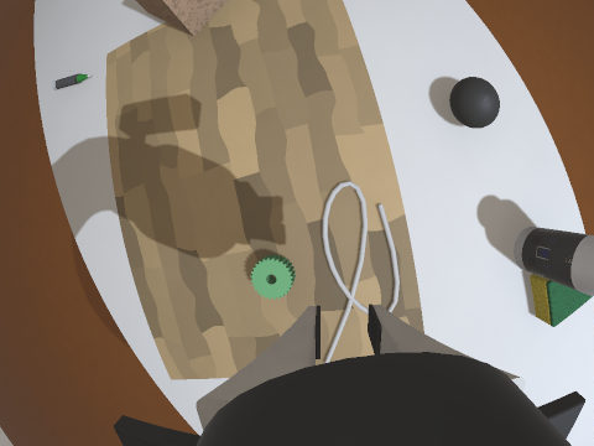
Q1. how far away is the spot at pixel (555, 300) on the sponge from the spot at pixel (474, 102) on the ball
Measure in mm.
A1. 212 millimeters

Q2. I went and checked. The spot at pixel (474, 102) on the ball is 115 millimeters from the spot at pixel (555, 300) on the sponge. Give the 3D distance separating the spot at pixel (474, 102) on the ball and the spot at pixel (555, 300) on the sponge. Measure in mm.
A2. 115 millimeters

